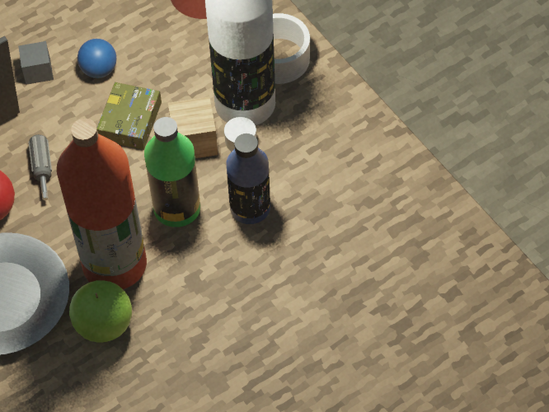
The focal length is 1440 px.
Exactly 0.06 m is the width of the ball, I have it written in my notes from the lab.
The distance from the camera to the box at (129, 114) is 2.21 m.
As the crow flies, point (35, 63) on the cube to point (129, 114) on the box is 0.18 m.
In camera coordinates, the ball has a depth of 2.24 m.
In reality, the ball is 0.06 m wide.
